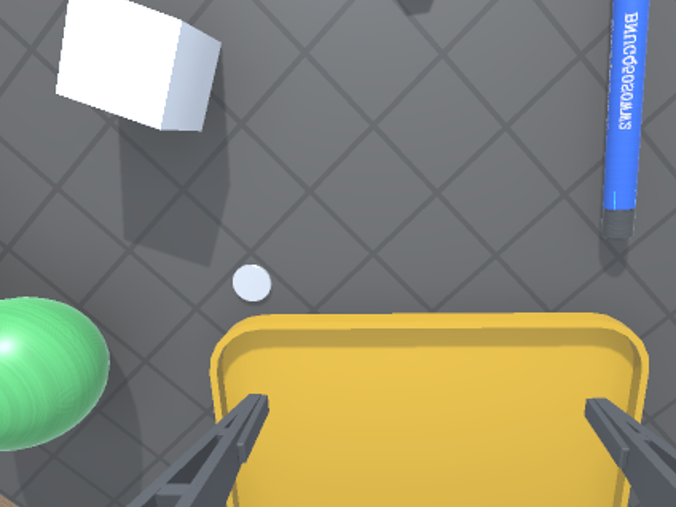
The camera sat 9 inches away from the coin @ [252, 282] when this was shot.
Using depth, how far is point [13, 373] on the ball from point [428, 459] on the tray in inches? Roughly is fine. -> 8
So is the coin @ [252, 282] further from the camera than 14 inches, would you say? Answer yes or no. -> no
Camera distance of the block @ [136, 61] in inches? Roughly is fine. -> 7
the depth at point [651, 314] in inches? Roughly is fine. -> 8
